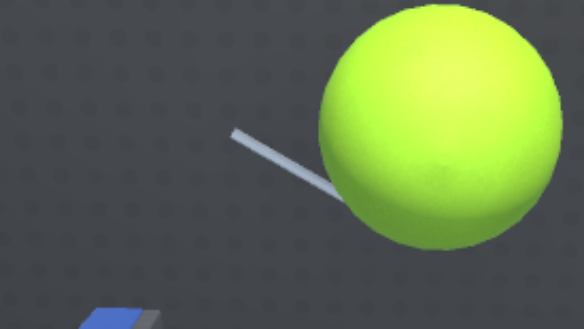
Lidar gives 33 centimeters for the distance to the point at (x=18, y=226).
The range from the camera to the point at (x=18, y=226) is 33 centimeters.
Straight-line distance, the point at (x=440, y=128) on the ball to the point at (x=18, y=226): 17 centimeters.
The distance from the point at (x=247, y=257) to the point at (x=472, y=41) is 13 centimeters.
